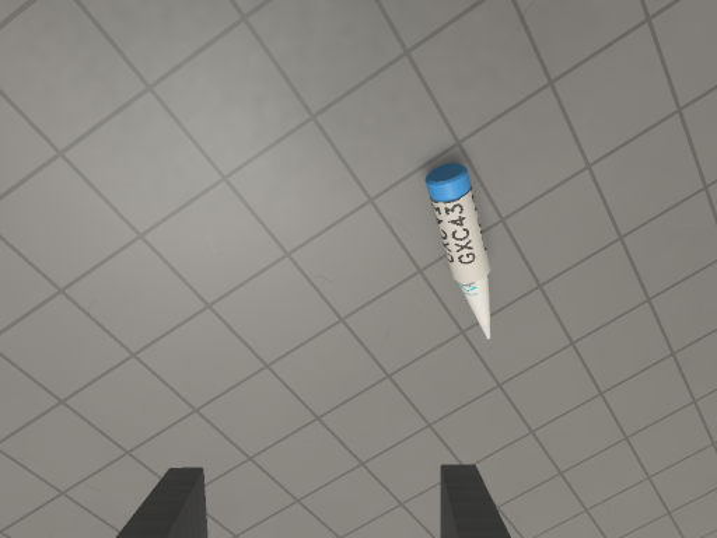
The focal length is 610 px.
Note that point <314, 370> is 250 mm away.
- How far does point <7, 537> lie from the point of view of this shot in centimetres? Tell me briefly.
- It's 27 cm away.
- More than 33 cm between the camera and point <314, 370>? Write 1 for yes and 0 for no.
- 0
